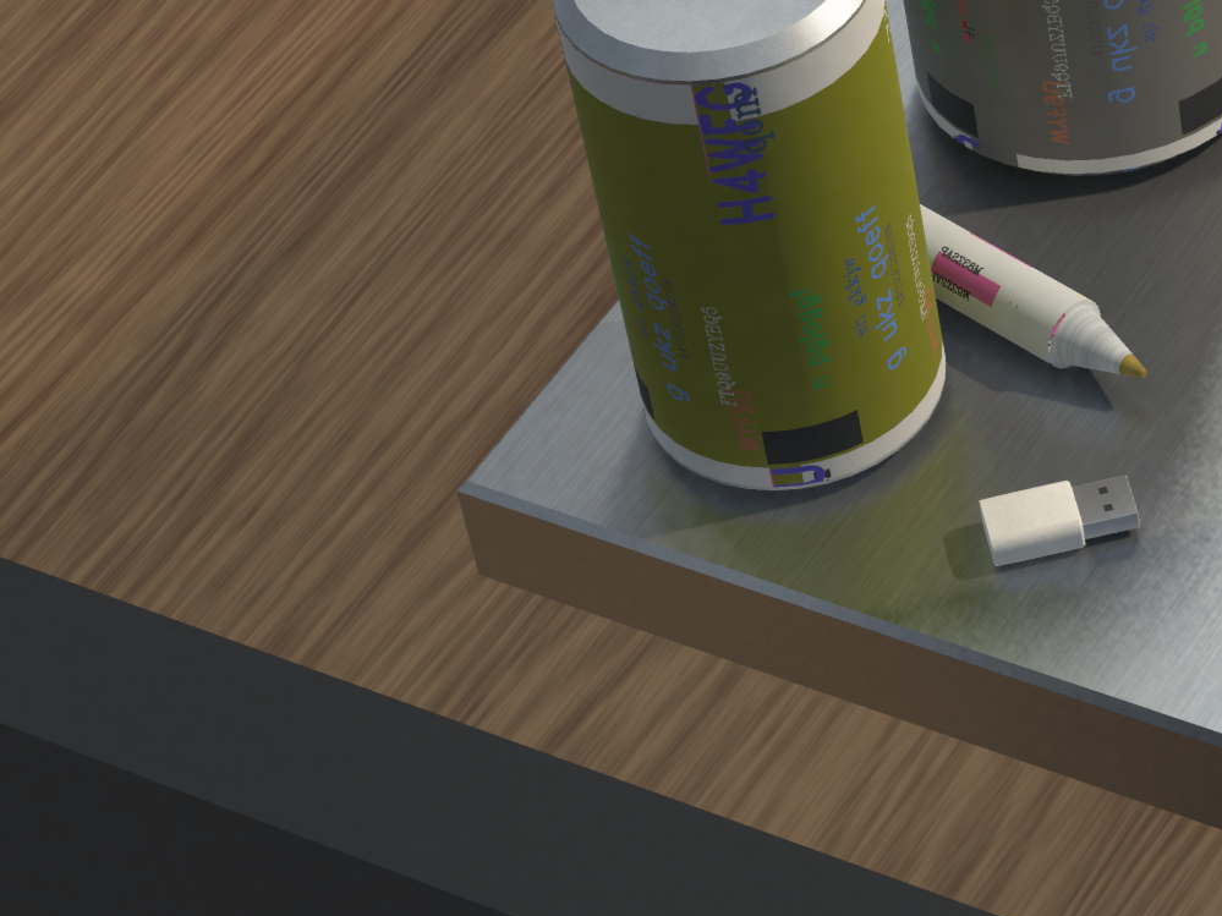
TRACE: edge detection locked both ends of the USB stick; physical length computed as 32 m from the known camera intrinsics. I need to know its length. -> It looks closer to 32 millimeters, so I'd double-check that 32 m.
